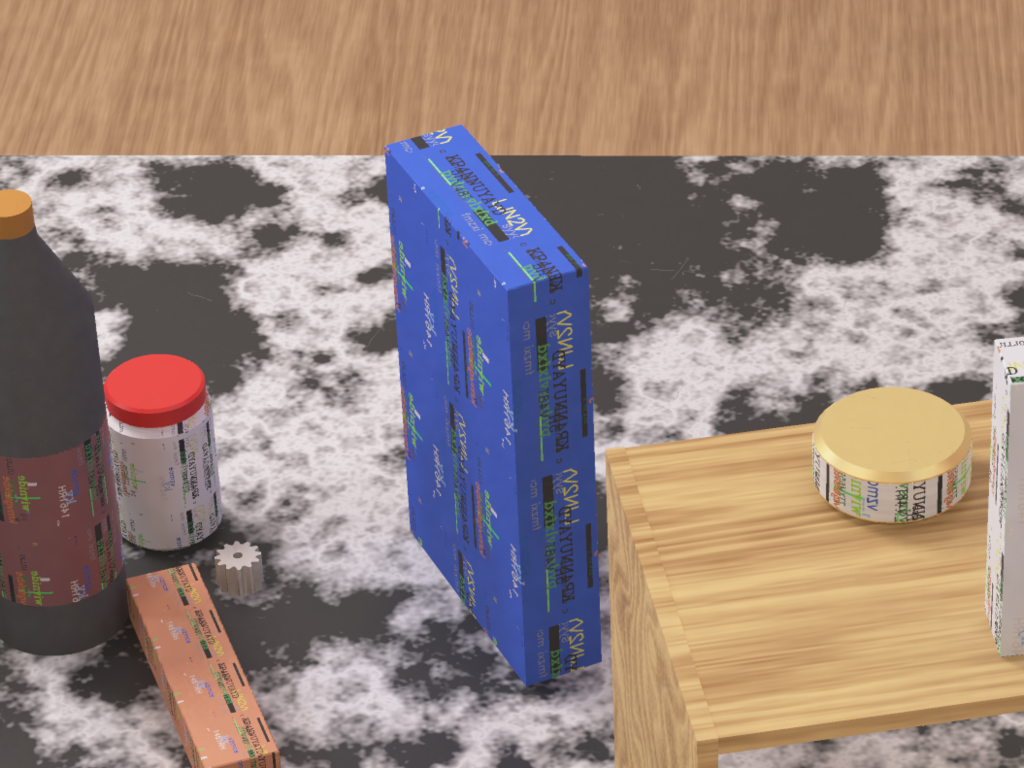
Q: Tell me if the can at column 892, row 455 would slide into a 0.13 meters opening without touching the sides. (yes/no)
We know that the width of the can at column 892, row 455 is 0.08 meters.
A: Yes
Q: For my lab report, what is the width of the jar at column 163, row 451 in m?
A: 0.06
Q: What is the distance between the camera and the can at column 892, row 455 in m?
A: 2.07
